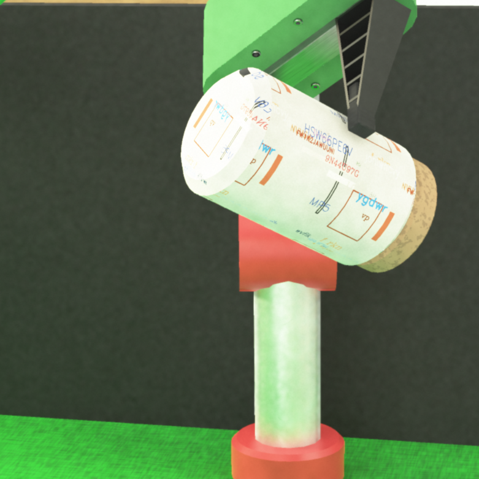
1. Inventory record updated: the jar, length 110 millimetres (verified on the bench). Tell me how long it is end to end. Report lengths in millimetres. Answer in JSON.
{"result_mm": 110}
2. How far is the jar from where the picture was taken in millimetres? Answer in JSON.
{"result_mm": 724}
